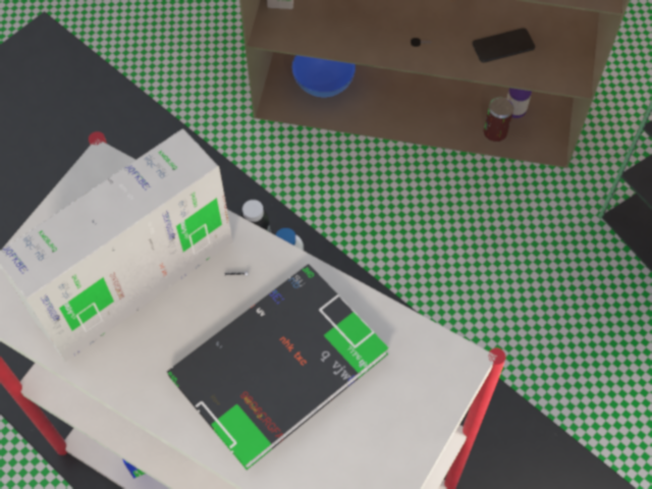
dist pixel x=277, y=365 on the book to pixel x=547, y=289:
1747 mm
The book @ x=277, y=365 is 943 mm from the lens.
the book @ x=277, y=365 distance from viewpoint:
943 mm
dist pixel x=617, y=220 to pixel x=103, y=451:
1574 mm
